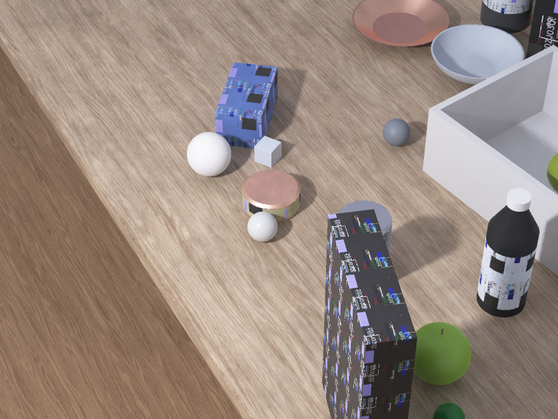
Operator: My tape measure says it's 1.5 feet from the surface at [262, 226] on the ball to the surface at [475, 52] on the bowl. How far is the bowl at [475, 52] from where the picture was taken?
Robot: 5.3 feet
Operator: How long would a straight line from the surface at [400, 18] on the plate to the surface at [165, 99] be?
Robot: 1.2 feet
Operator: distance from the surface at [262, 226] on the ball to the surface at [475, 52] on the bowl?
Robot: 1.5 feet
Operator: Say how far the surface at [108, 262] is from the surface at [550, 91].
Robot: 2.8 feet
